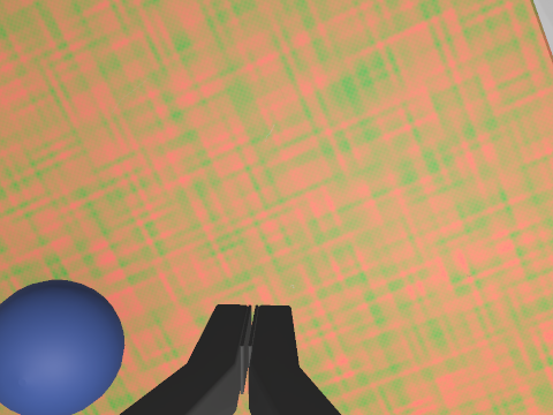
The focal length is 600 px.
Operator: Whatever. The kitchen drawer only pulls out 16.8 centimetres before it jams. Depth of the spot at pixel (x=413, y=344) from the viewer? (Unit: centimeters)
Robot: 32.3
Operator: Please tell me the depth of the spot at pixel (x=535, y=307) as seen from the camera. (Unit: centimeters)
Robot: 31.4
